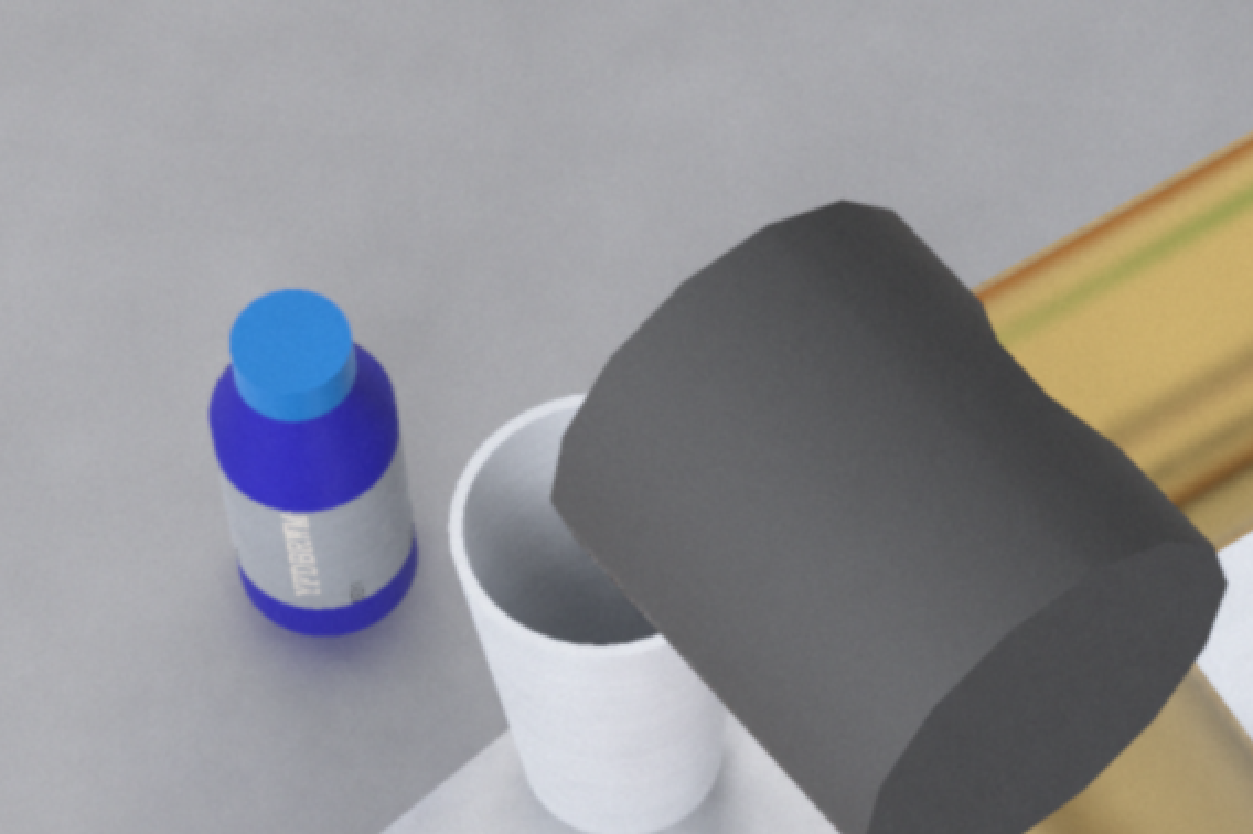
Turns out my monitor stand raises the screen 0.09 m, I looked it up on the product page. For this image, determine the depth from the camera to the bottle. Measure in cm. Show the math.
Actual size ≈ 4.5 cm
Edges: (220, 477), (401, 447)
Size in pixels = √((401 − 220)² + (477 − 447)²) = 183 px
Focal length ≈ 5820 px
Depth = focal length × actual size ÷ size in pixels = 5820 × 4.5 ÷ 183 = 143.1 cm
